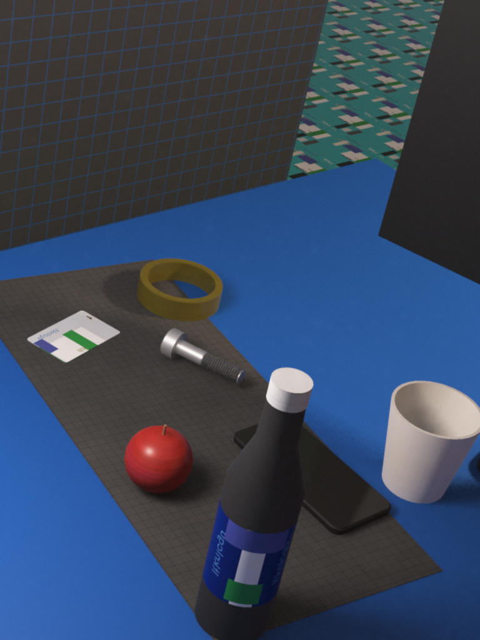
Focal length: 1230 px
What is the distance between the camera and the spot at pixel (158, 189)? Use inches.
69.3 inches
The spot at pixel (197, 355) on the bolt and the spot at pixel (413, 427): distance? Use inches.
10 inches
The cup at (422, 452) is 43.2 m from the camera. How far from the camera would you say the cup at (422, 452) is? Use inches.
About 43.2 inches, going by the photo. Is 43.2 m a typo?
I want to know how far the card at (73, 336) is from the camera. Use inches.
49.6 inches
